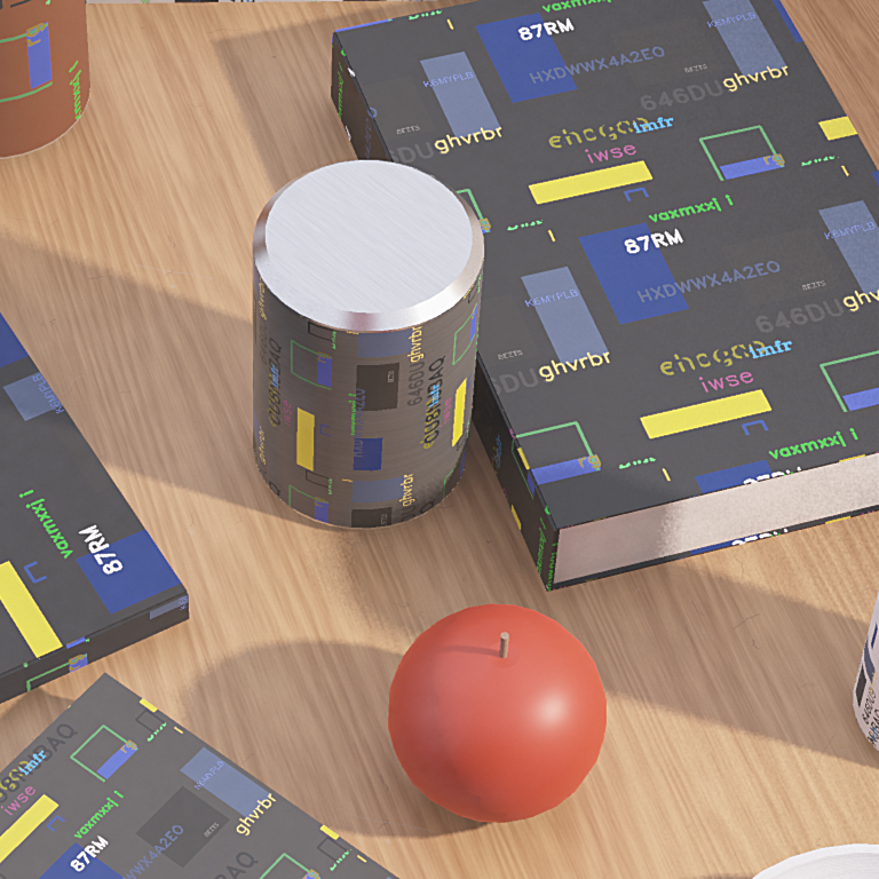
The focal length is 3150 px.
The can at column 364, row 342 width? ~72 millimeters
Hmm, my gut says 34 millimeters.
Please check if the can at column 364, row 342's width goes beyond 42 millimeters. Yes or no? yes
